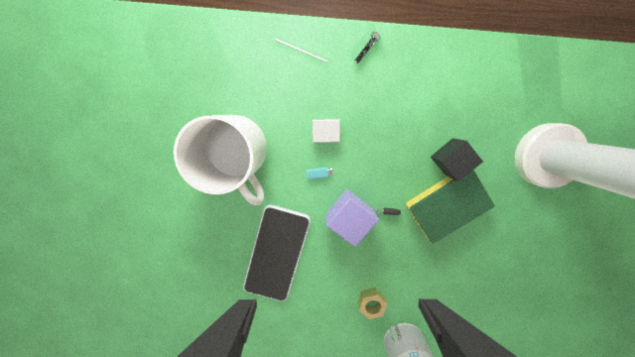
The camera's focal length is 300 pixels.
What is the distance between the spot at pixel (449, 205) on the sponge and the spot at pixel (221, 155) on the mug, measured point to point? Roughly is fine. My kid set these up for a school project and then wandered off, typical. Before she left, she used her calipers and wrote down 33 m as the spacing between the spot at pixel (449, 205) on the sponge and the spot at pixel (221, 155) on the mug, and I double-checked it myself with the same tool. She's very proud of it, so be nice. I think there's been a mix-up: it looks like 33 centimeters, not 33 m.
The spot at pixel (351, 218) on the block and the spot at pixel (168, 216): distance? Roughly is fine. approx. 28 centimeters
